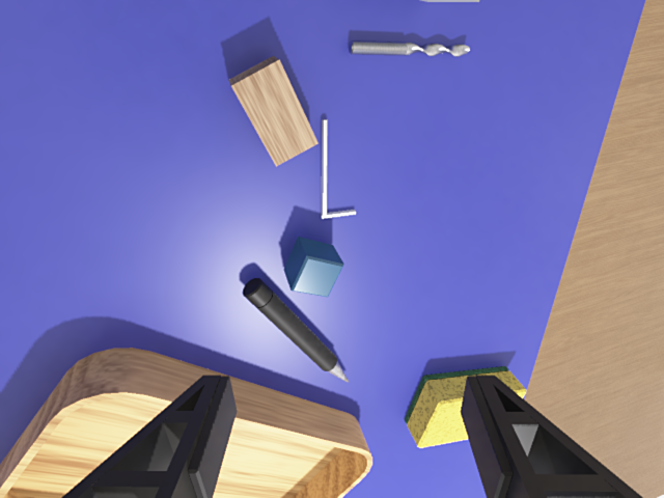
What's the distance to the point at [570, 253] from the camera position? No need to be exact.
About 149 cm.
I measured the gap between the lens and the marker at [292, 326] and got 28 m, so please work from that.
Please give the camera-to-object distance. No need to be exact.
I think there's been a mix-up: it looks like 28 cm, not 28 m.
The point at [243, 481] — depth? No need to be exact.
About 39 cm.
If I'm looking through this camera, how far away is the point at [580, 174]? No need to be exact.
About 31 cm.
